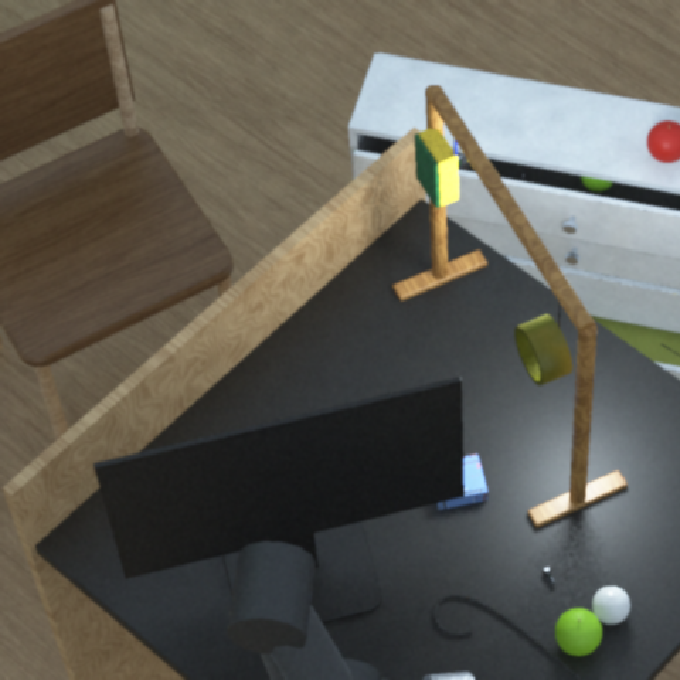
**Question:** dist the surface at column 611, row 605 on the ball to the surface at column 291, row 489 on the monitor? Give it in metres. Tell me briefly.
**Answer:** About 0.52m apart.

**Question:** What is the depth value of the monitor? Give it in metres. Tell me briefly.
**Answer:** Looks like 3.28m.

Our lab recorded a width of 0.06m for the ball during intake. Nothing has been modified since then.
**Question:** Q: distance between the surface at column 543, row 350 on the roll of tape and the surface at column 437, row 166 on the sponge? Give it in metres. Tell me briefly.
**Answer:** Straight line: 0.38m.

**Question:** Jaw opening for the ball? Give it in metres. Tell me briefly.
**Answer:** It's 0.06m, as stated.

